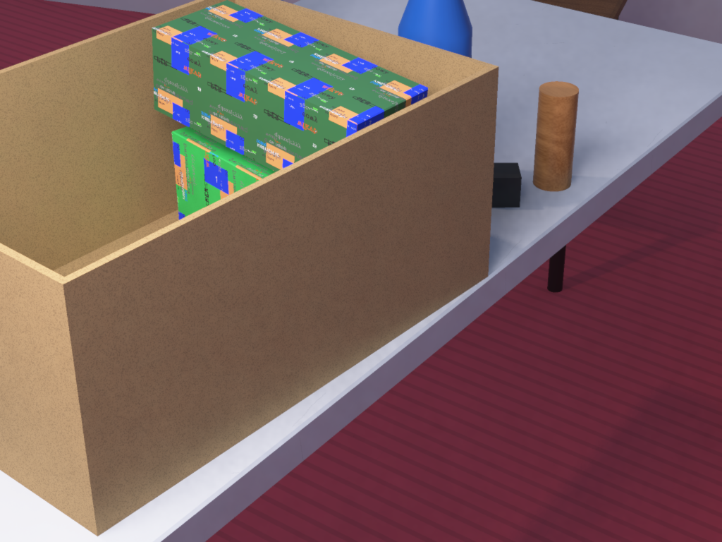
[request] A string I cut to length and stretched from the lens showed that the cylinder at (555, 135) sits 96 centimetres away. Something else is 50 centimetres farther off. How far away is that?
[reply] That comes to 146 centimetres.
